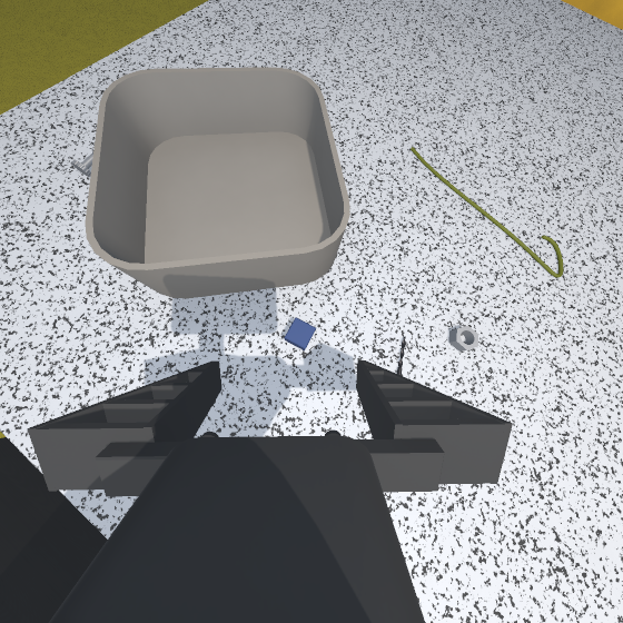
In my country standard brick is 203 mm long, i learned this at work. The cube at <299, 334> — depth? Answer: 173 mm
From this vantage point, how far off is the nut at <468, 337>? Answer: 197 mm
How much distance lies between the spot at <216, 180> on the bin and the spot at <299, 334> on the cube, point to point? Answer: 183 mm
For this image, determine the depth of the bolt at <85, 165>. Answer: 212 mm
